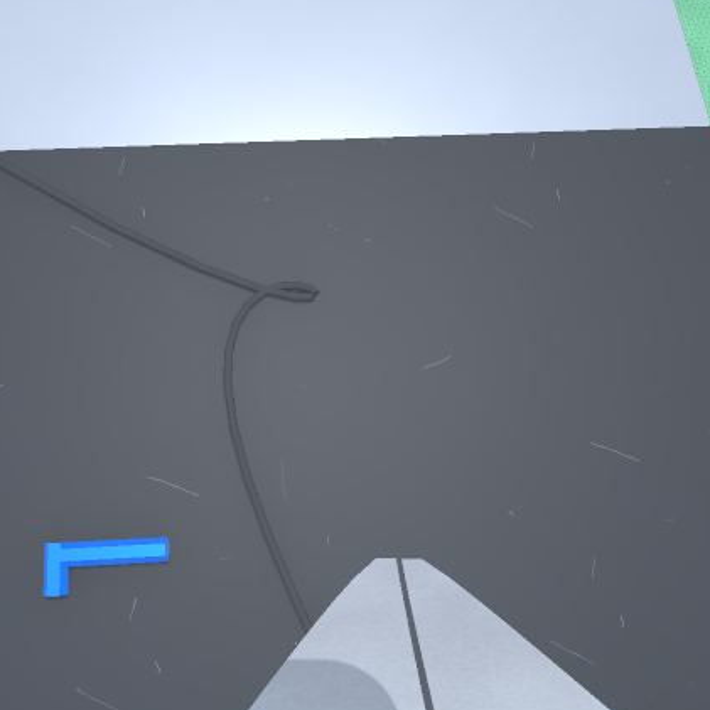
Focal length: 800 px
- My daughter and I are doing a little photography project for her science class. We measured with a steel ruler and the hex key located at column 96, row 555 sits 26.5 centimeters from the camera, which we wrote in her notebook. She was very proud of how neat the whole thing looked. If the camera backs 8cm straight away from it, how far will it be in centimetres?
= 34.5
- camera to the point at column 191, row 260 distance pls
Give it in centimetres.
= 29.4
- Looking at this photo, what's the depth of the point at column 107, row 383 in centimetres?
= 28.4
